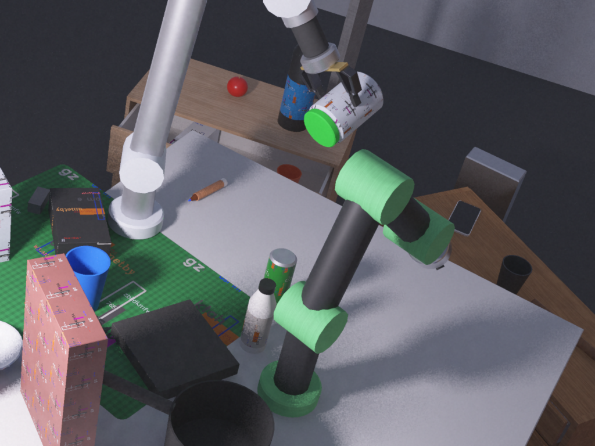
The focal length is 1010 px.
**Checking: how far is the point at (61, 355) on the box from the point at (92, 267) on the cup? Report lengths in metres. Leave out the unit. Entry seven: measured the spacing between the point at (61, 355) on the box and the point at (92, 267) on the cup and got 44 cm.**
0.44

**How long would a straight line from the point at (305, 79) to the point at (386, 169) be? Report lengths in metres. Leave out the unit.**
0.44

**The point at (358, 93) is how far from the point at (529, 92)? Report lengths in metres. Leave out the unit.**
3.04

